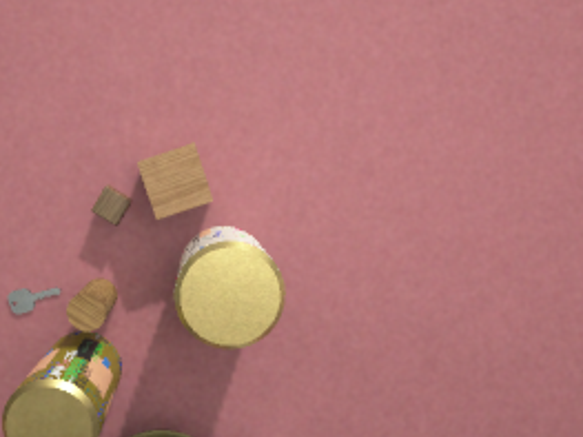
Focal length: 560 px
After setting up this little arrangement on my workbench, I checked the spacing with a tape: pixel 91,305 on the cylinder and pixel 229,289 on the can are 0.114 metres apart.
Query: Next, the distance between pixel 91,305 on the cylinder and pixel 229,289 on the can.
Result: 0.114 metres
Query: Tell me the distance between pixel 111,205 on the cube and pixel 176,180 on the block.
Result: 0.06 metres
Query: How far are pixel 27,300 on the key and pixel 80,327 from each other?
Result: 0.083 metres
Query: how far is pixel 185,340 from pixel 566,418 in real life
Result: 0.347 metres
